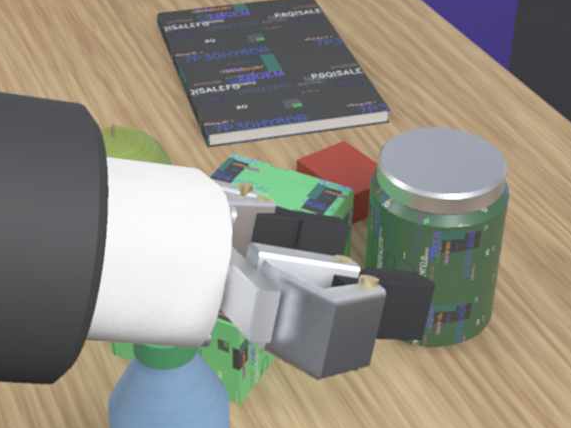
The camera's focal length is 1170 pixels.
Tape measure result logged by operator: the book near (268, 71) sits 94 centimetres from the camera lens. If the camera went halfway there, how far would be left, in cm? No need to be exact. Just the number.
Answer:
47
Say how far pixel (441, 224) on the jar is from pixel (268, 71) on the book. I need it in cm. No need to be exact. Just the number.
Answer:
34
